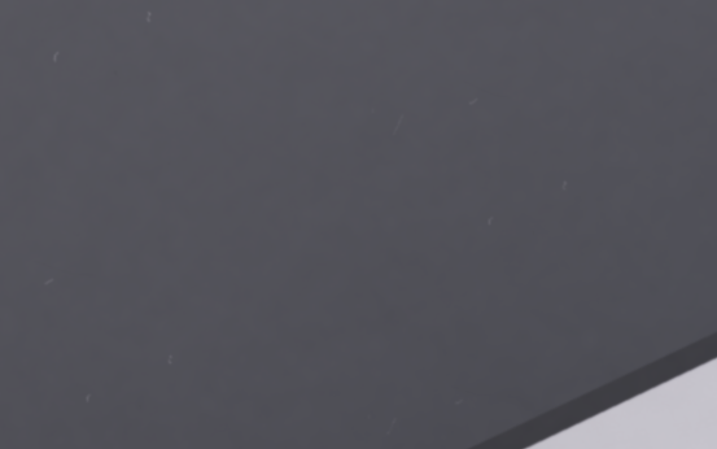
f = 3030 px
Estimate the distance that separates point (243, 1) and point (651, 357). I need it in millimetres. Around 190mm.
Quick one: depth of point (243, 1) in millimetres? Around 537mm.
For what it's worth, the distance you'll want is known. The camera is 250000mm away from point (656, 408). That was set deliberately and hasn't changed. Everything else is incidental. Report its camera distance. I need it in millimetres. That 250000mm doesn't fit this picture. I'd estimate 873mm.
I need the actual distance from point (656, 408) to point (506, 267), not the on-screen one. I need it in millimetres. Around 248mm.
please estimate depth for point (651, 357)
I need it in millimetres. Around 690mm.
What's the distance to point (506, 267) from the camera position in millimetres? Around 635mm.
